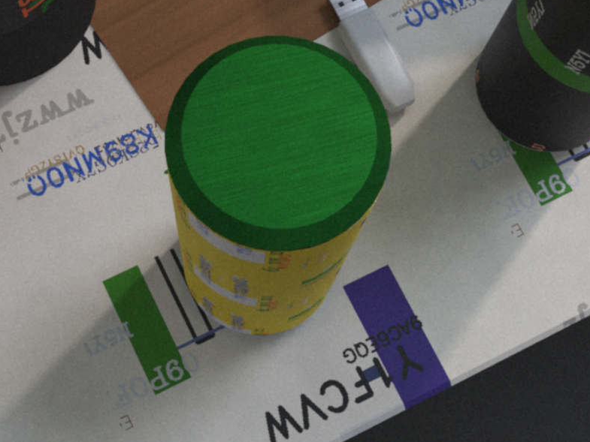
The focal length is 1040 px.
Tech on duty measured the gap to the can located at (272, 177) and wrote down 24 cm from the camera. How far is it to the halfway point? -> 12 cm
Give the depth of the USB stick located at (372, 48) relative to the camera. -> approx. 38.8 cm
